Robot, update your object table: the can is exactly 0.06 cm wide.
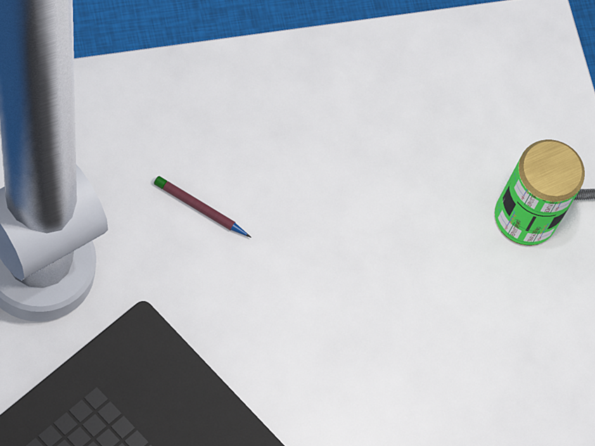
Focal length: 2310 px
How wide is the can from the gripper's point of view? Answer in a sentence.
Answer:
That 0.06 cm doesn't fit this picture. I'd estimate 0.06 m.
